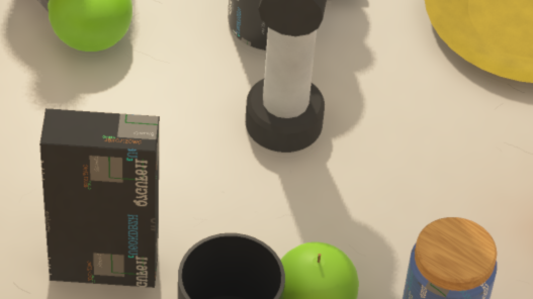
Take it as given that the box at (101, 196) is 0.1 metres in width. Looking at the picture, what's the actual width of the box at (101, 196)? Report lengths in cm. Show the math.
Real span = 10.0 cm (given)
No estimate is needed, so the answer is 10.0 cm.
